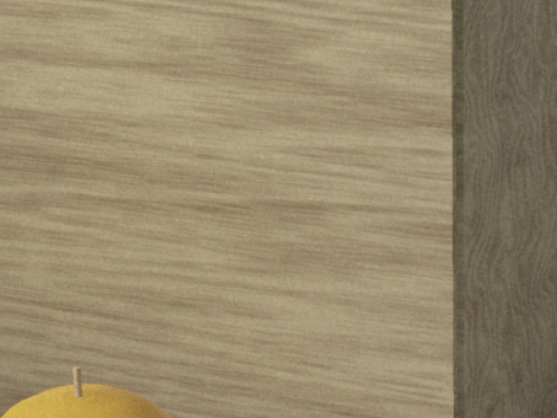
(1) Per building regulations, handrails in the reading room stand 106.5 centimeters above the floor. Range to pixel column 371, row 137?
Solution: 77.5 centimeters
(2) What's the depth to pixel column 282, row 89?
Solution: 78.6 centimeters
